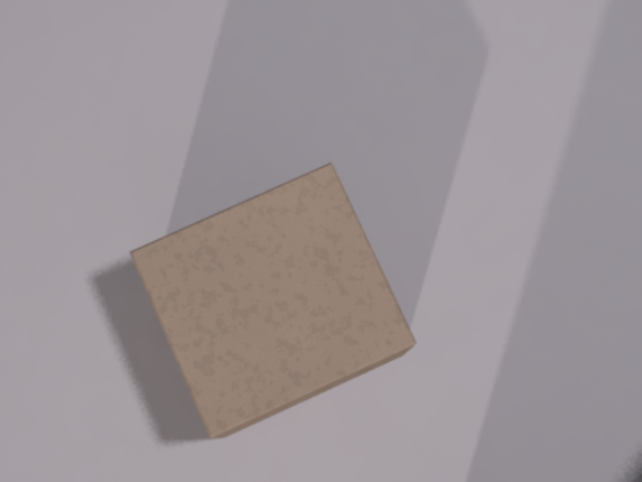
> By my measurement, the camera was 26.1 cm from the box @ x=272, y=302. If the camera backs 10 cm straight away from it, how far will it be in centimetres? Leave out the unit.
36.1
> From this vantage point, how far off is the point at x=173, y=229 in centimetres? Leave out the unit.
30.8
